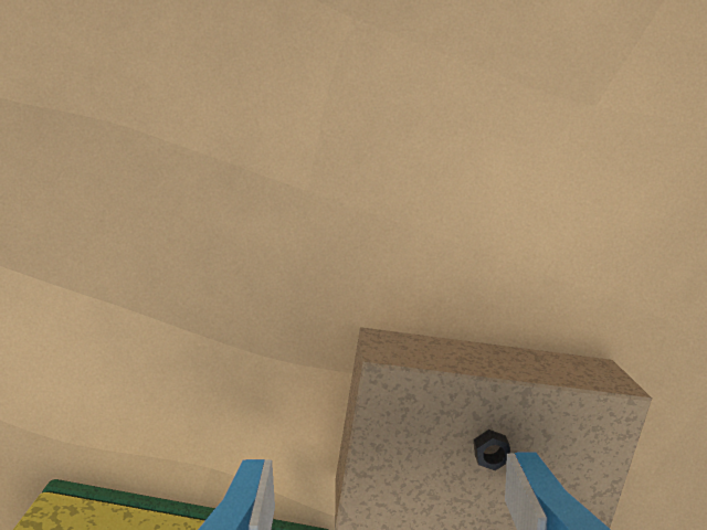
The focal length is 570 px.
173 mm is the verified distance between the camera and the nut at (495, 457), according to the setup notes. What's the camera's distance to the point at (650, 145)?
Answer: 178 mm
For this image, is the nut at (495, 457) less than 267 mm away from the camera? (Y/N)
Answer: Y
